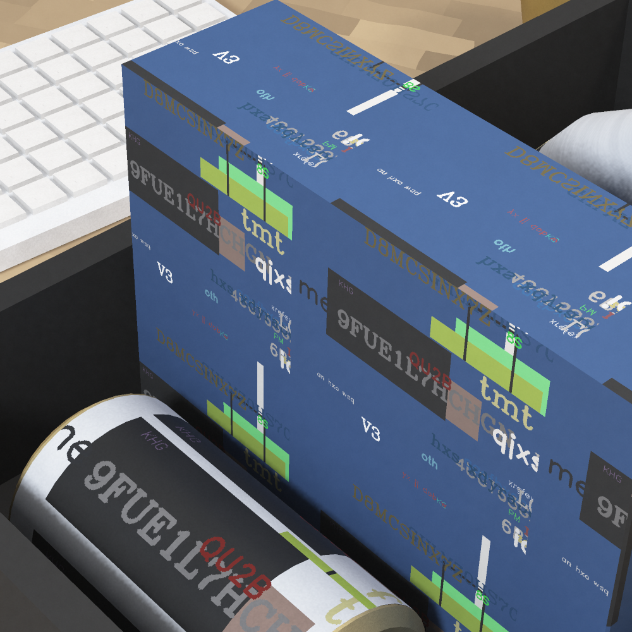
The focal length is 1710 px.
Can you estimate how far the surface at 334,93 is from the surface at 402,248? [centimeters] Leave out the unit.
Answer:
7.4
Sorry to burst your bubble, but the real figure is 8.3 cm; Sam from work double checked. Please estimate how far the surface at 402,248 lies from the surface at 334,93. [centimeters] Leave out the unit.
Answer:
8.3
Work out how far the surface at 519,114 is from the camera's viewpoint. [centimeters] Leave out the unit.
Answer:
77.3
